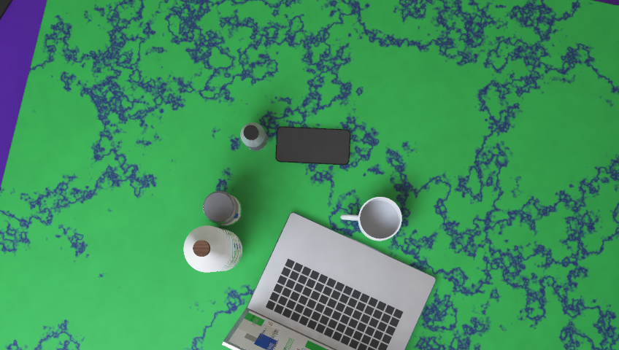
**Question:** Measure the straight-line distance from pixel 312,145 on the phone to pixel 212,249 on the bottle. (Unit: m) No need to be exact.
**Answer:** Approximately 0.4 m.

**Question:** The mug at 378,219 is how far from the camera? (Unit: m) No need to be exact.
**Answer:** Approximately 2.2 m.

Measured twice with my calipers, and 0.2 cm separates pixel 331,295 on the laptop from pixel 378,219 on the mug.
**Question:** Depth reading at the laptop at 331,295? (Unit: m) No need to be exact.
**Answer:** Approximately 2.2 m.

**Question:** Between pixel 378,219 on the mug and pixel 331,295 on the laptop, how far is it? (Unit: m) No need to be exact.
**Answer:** That 0.2 cm doesn't fit this picture. I'd estimate 0.2 m.

